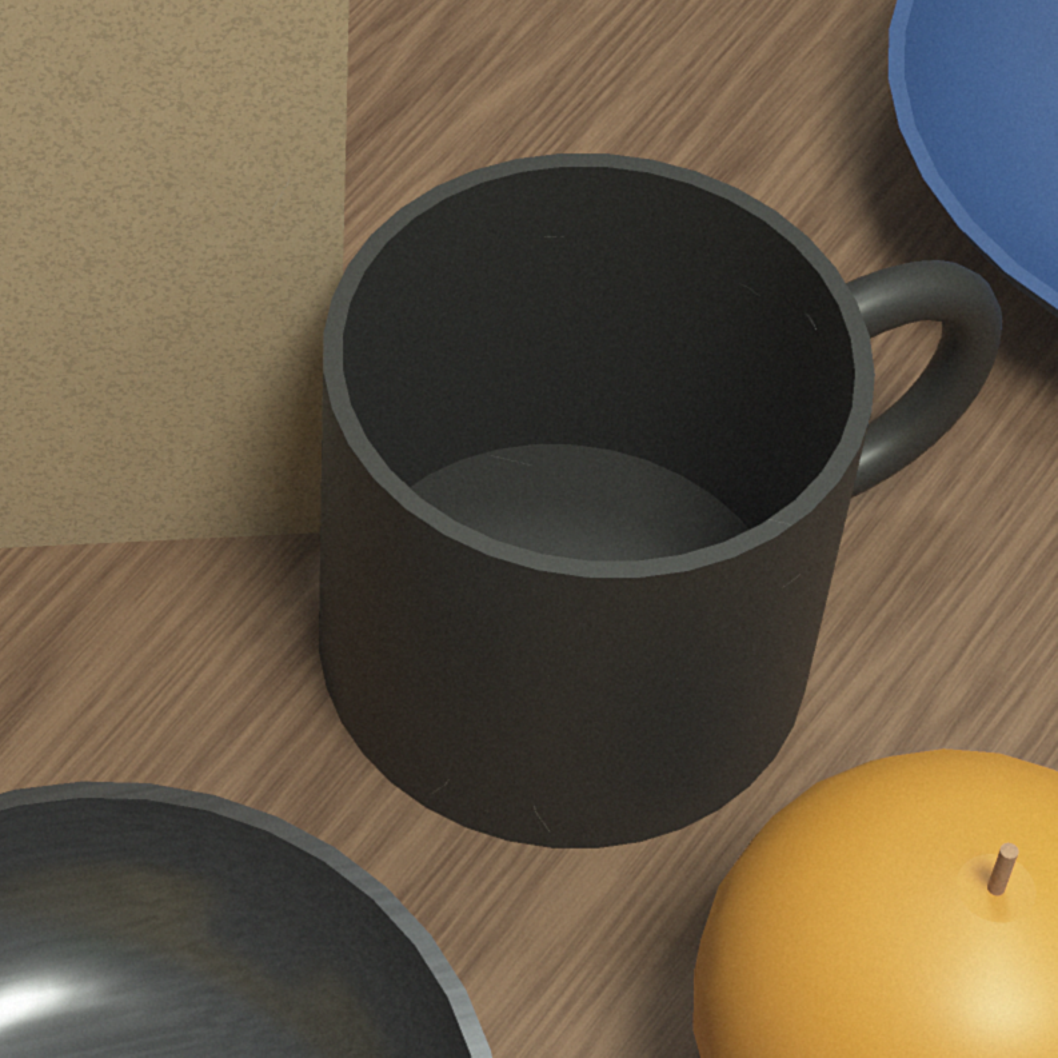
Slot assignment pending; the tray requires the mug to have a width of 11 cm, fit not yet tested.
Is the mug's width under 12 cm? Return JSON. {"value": true}
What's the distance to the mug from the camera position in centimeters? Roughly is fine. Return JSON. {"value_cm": 57}
